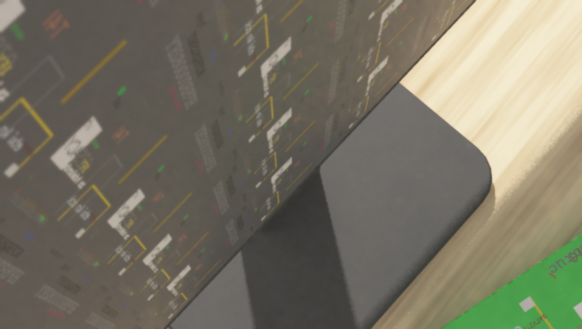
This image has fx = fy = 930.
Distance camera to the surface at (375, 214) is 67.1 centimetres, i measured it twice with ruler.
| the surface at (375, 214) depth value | 67.1 centimetres |
